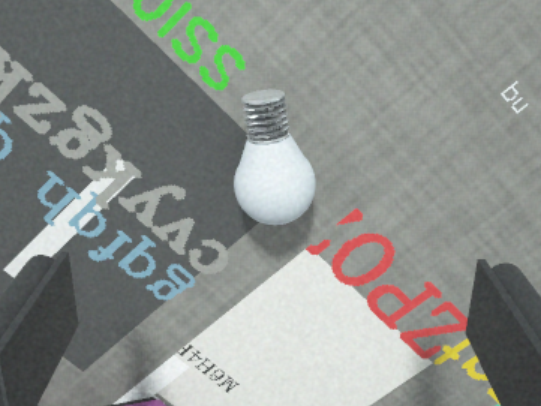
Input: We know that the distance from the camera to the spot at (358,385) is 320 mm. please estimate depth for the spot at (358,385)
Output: 320 mm
